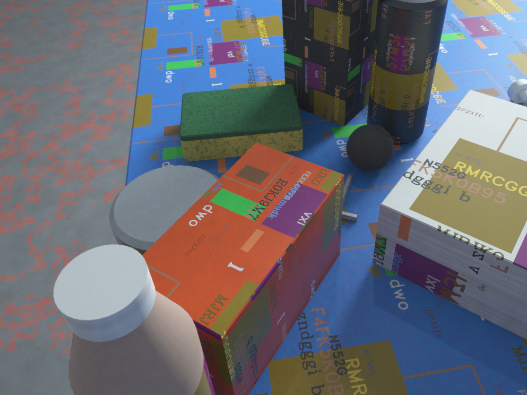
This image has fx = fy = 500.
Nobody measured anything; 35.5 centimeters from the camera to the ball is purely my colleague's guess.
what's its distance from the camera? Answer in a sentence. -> The distance from the camera to the ball is 40.4 centimeters.
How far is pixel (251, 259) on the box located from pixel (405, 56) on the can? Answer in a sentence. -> Measured point to point, pixel (251, 259) on the box and pixel (405, 56) on the can are 21.8 centimeters apart.
